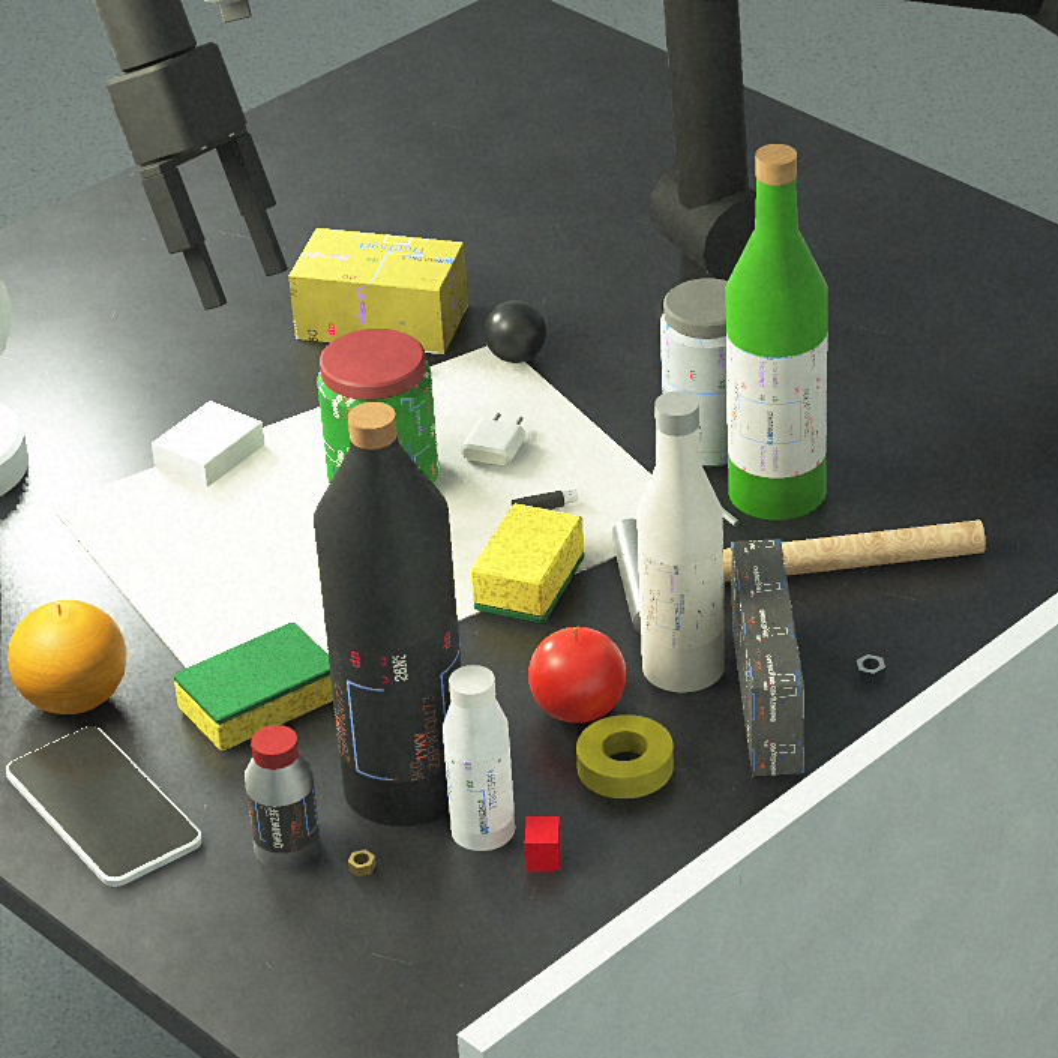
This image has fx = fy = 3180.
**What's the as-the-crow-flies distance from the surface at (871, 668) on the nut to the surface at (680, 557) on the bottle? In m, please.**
0.18 m

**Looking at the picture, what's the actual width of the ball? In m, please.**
0.05 m

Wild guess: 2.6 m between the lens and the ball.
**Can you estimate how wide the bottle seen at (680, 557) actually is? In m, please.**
0.06 m

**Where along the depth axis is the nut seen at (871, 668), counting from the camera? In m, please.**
2.3 m

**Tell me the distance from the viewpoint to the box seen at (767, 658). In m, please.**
2.18 m

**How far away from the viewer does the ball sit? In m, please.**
2.58 m

